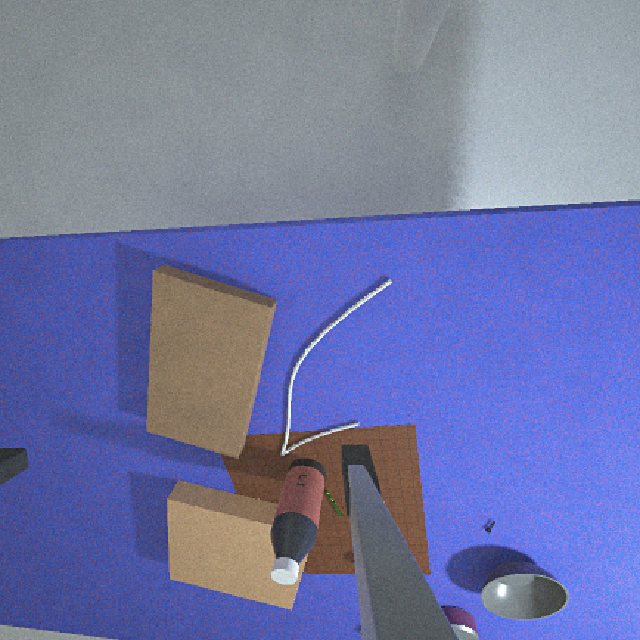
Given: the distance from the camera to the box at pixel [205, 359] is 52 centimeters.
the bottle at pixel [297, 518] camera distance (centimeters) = 50.6
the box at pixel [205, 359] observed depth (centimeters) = 52
